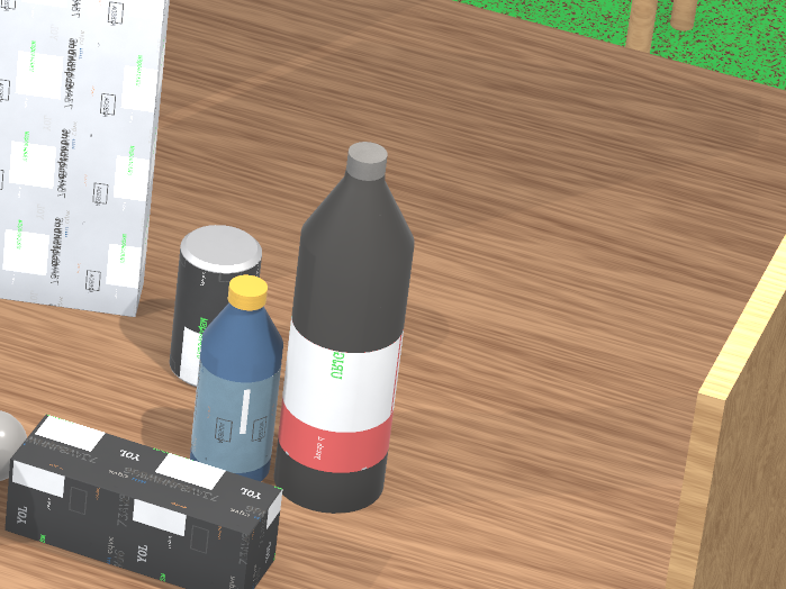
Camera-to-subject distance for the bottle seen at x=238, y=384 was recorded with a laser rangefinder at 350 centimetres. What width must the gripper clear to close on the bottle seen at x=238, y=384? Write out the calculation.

Depth = 350.0 cm (as stated)
Edges: (198, 372), (279, 380)
Apparent size = √((279 - 198)² + (380 - 372)²) = 81 px
Focal length ≈ 5160 px
Real size = depth × apparent size / focal length = 350.0 × 81 / 5160 = 5.5 cm
